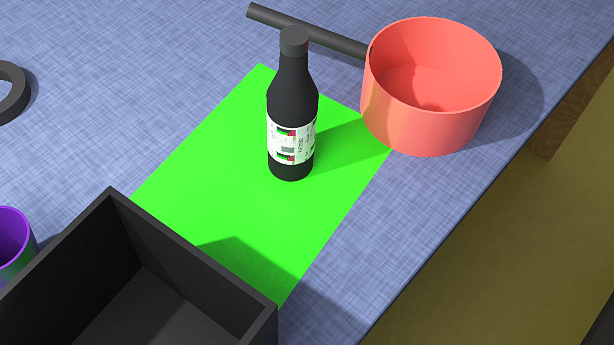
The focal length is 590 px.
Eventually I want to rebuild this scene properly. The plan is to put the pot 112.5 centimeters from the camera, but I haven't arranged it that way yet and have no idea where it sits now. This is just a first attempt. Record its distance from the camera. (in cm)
85.3 cm.
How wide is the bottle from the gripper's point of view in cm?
5.7 cm.
